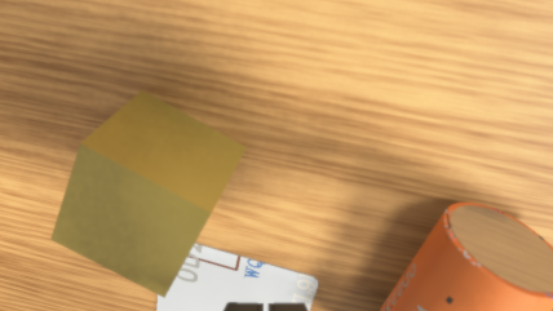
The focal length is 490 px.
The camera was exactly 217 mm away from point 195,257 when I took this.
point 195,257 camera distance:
217 mm
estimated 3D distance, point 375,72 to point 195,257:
113 mm
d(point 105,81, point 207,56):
42 mm
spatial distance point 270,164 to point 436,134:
60 mm
